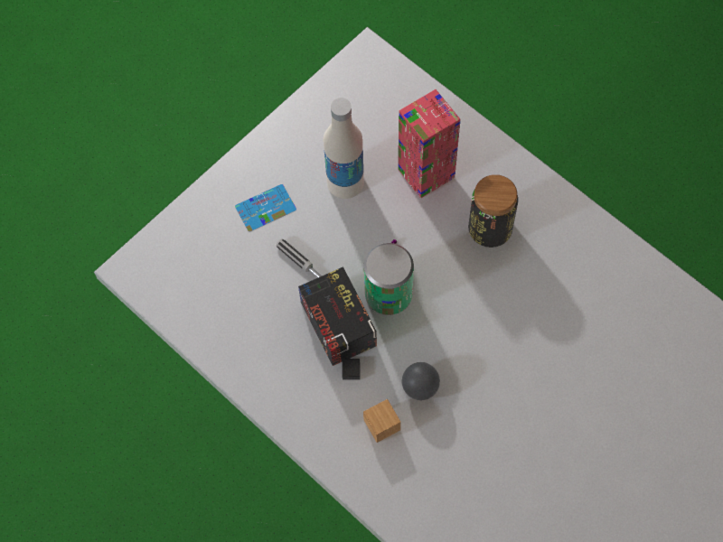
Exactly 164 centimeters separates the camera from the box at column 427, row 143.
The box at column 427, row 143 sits 164 centimeters from the camera.
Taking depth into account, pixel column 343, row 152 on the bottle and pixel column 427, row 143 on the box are 11 centimeters apart.
